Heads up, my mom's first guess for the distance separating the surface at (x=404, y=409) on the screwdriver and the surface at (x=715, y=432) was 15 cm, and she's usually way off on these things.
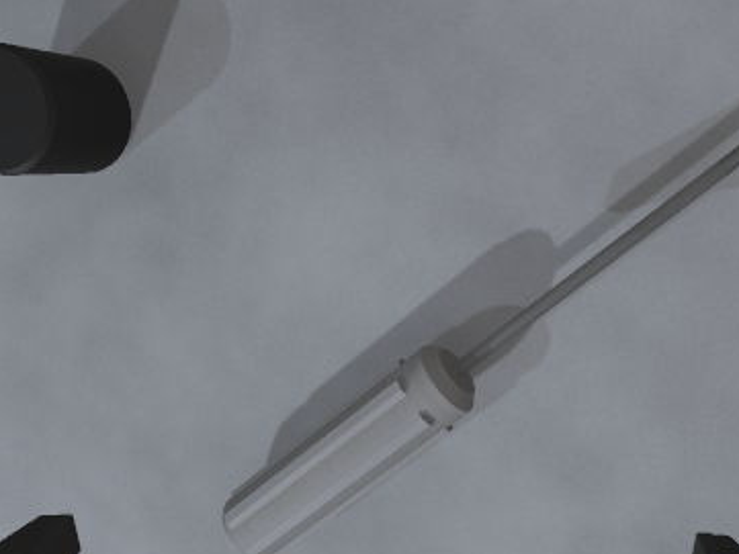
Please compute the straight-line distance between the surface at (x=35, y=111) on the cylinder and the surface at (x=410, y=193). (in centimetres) I'd say 8.6 cm.
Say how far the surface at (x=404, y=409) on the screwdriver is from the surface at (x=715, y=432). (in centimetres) Around 7.3 cm.
